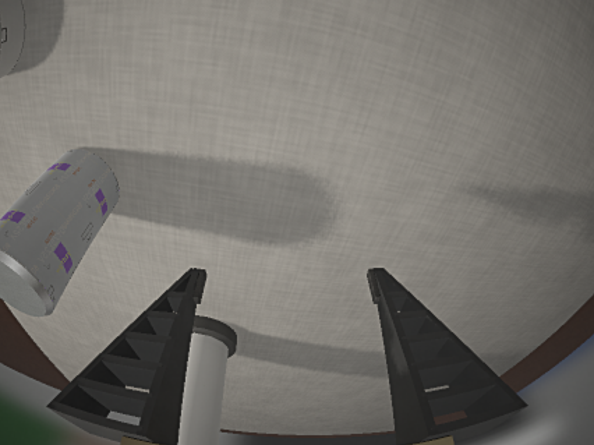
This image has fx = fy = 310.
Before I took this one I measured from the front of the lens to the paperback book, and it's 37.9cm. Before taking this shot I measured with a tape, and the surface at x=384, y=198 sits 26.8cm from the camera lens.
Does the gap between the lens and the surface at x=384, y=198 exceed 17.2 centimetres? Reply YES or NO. YES.
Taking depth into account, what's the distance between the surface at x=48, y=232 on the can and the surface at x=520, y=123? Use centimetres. 38.3 centimetres.
